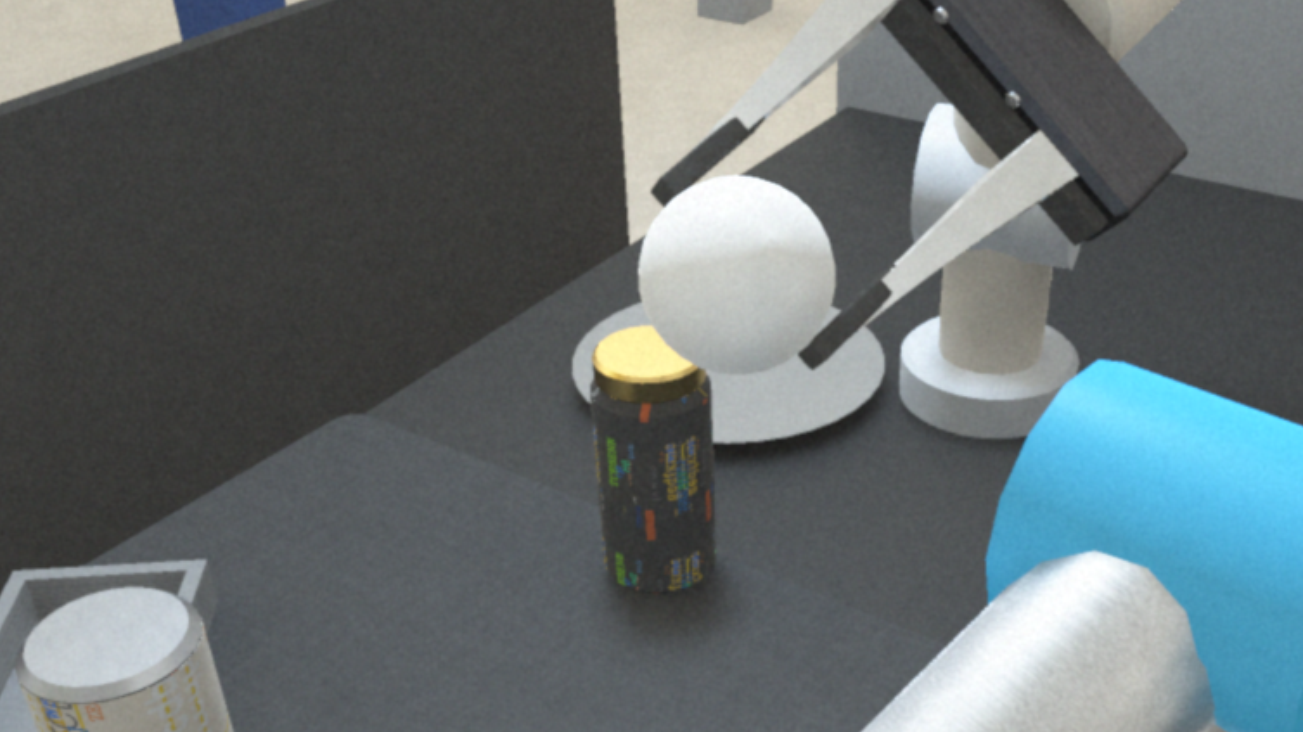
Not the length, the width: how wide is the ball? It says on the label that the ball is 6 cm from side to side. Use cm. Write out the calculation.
Real size ≈ 6.0 cm (your figure)
No estimate is needed, so the answer is 6.0 cm.
